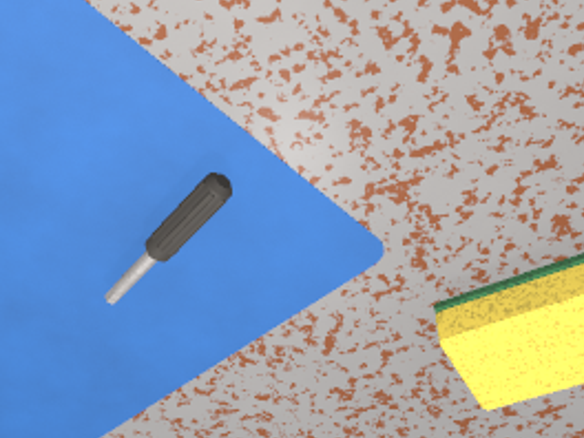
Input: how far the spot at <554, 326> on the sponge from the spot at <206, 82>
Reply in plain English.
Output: I'd say 21.1 cm.
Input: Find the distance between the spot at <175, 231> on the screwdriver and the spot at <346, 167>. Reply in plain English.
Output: About 8.7 cm, straight-line.
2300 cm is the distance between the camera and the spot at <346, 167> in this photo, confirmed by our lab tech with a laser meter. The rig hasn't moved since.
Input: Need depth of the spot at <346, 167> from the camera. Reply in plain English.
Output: I think there's been a mix-up: it looks like 46.9 cm, not 2300 cm.
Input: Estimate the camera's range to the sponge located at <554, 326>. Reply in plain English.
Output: I'd say 49.9 cm.
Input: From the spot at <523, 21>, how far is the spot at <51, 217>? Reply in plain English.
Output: They're about 23.9 cm apart.
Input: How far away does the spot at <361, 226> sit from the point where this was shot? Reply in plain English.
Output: 49.3 cm from the camera.
